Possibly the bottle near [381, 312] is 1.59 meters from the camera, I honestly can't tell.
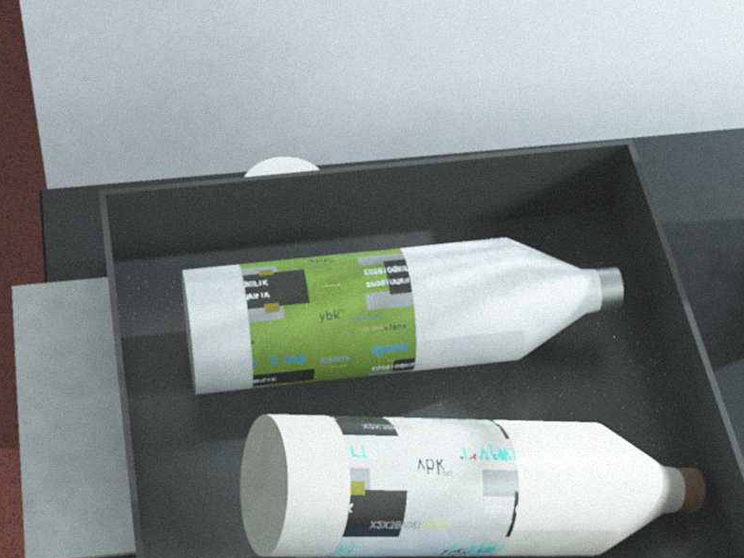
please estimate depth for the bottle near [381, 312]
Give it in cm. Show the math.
Actual size ≈ 31.5 cm
Edges: (186, 332), (622, 287)
Size in the image = √((622 - 186)² + (332 - 287)²) = 438 px
Focal length ≈ 1810 px
Distance = focal length × actual size / size in the image = 1810 × 31.5 / 438 = 130.2 cm
